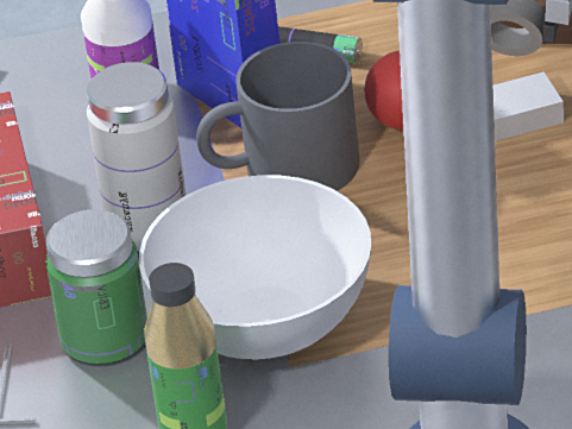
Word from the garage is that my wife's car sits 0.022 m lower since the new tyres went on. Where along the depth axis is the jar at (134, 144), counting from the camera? around 2.35 m
